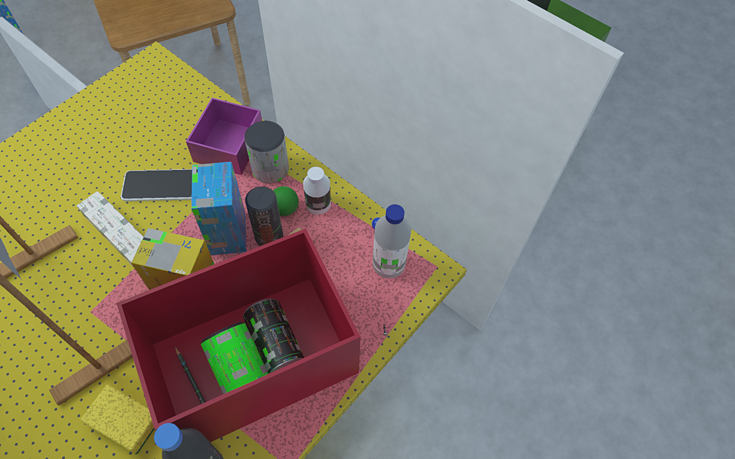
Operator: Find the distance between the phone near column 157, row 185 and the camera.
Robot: 1.191 meters
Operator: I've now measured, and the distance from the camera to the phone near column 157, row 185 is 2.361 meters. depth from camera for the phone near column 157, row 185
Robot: 2.361 meters
